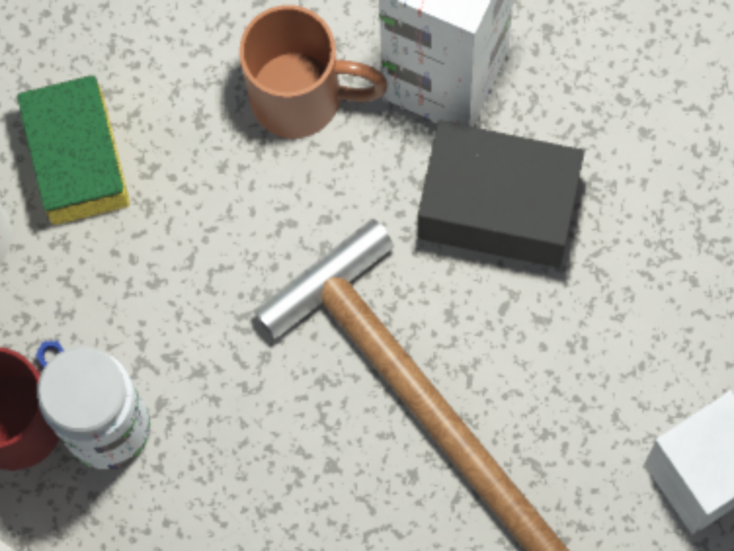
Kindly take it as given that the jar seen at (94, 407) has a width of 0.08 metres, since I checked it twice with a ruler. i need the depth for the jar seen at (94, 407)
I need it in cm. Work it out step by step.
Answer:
Real size ~ 8.0 cm (from the question)
Edges: (56, 432), (131, 383)
Size in the image = sqrt((131 - 56)**2 + (432 - 383)**2) = 90 px
Focal length ~ 2290 px
Distance from the camera = focal length * real size / size in the image = 2290 * 8.0 / 90 = 203.6 cm
